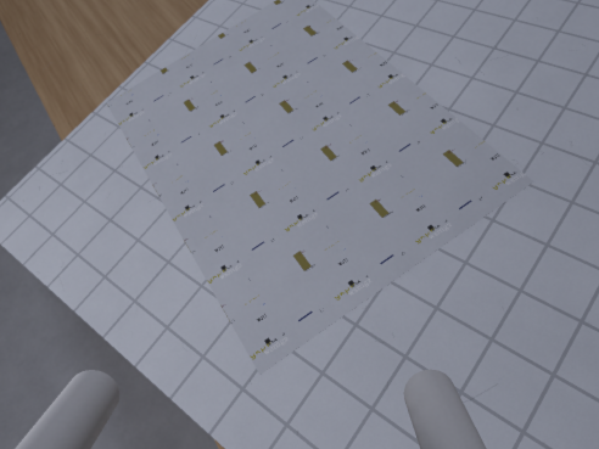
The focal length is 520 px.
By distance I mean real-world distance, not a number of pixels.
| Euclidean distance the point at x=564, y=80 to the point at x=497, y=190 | 10.5 centimeters |
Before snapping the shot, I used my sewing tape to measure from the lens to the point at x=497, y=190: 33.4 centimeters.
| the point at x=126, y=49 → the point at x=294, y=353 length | 35.6 centimeters |
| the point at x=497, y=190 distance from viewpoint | 33.4 centimeters |
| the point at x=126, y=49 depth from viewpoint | 50.6 centimeters |
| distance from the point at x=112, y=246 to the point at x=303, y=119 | 17.3 centimeters |
